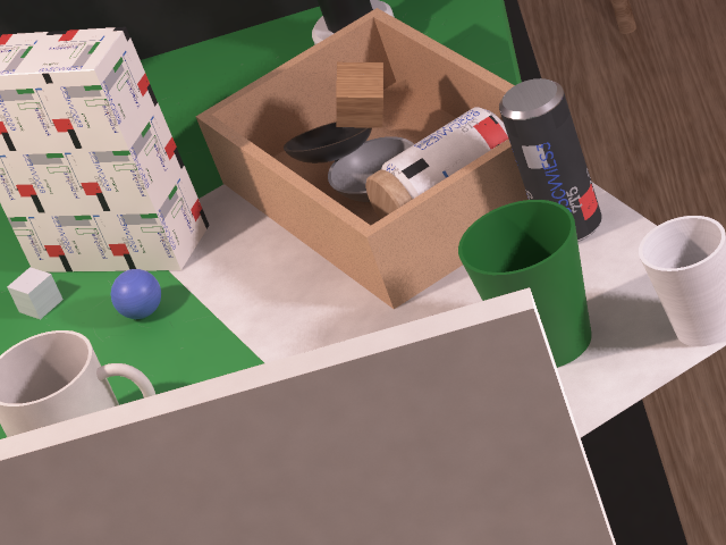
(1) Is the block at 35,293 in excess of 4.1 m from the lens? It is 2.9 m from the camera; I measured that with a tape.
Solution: No.
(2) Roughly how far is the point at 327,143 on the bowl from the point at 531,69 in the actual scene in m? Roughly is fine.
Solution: I get 0.5 m.
